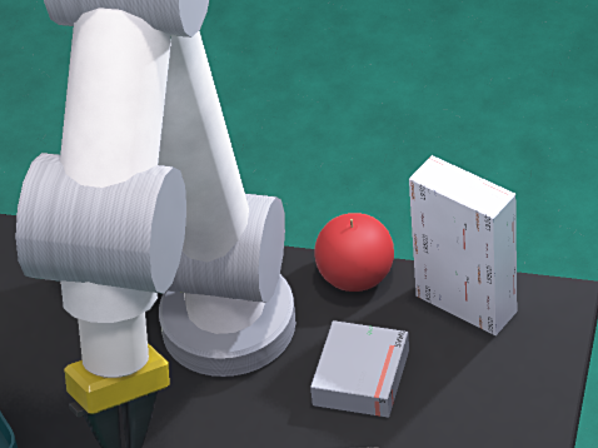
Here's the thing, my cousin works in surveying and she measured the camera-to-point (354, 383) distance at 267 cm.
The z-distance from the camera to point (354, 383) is 267 cm.
